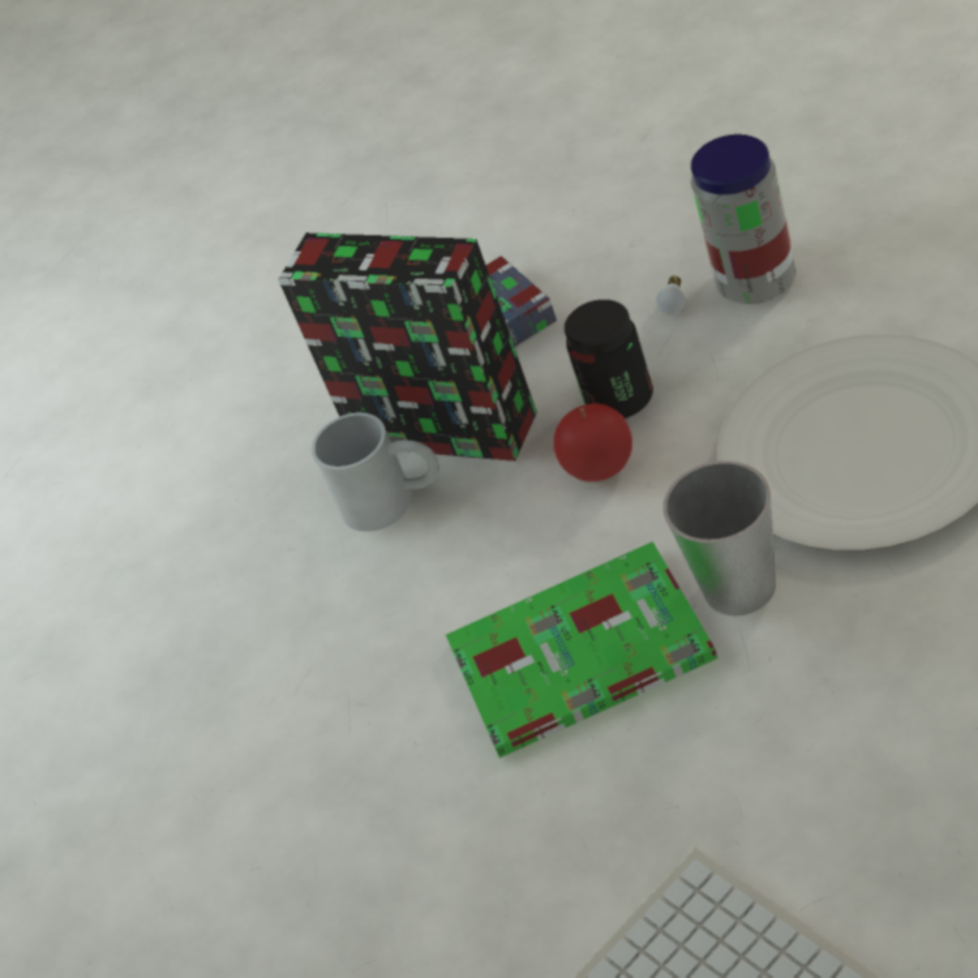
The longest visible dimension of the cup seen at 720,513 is 0.12 m.
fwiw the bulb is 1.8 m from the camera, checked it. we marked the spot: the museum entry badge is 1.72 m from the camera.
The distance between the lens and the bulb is 1.8 m.
